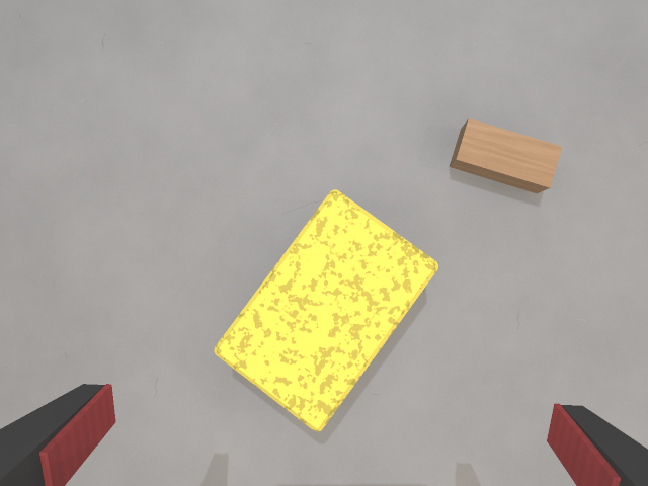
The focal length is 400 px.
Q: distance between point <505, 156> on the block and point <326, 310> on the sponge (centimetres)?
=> 11
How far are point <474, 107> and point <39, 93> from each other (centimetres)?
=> 22.5
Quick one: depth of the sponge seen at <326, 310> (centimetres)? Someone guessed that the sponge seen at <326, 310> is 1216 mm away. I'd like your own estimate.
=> 16.6
